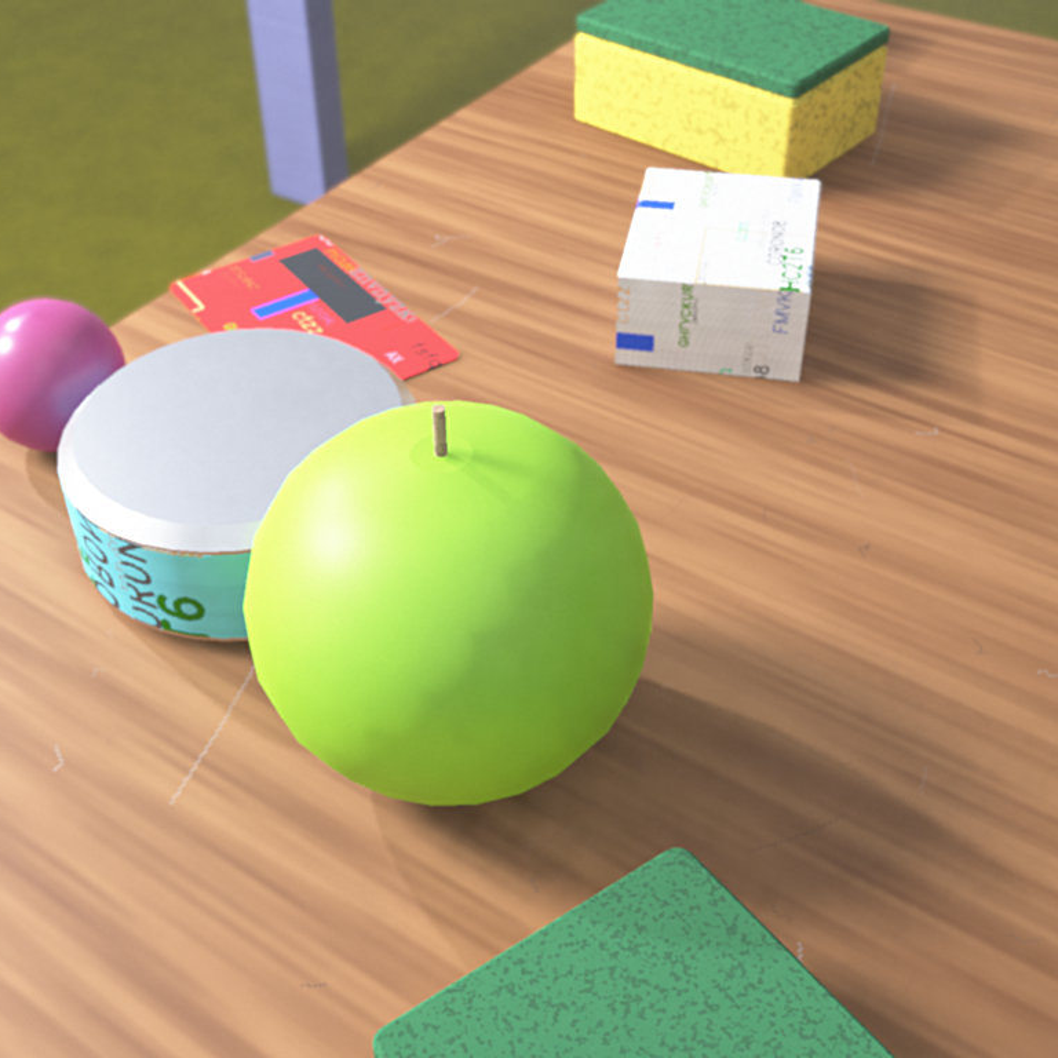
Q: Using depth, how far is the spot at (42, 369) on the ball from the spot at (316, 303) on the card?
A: approximately 10.3 cm
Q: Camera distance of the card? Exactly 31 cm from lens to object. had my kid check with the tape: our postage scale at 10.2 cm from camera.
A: 31 cm
